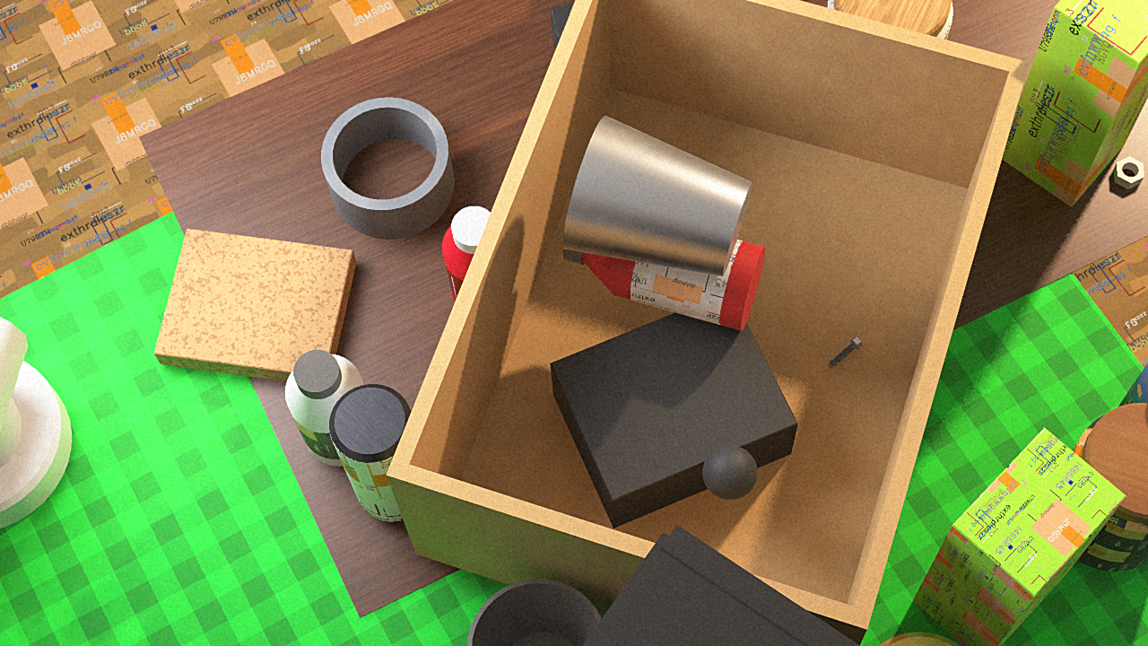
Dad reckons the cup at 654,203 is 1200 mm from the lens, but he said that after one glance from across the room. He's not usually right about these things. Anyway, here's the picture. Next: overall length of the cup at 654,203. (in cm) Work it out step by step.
Depth ≈ 117.2 cm
Edges: (576, 179), (738, 233)
Size in pixels = √((738 − 576)² + (233 − 179)²) = 171 px
Focal length ≈ 1870 px
Actual size = depth × size in pixels ÷ focal length = 117.2 × 171 ÷ 1870 = 10.7 cm
